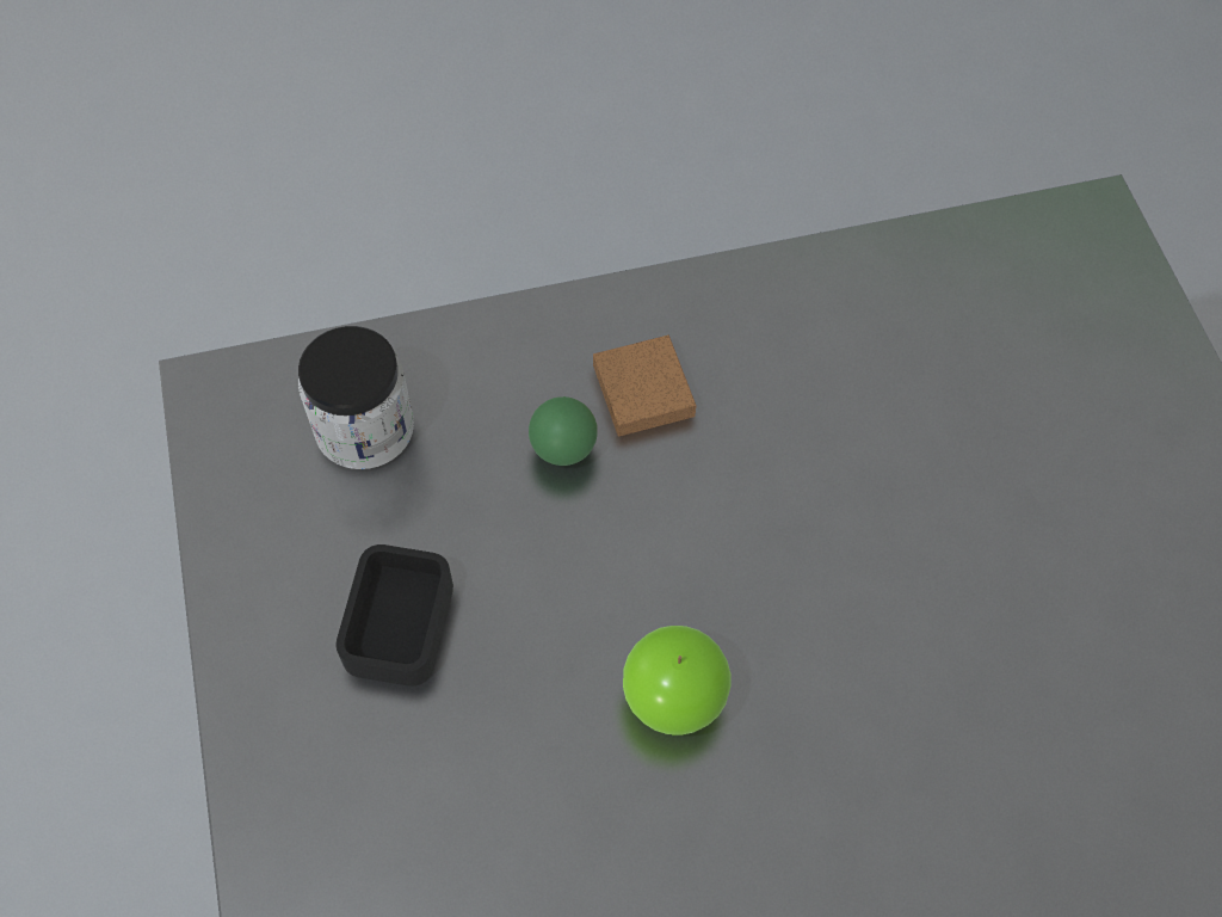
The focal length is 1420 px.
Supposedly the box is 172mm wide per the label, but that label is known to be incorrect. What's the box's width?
Just about 69mm.
